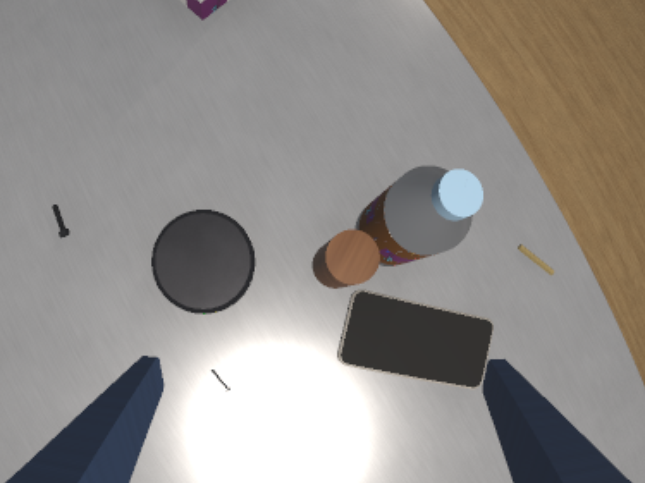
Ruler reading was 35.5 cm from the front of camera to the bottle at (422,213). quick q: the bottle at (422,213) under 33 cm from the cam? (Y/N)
N

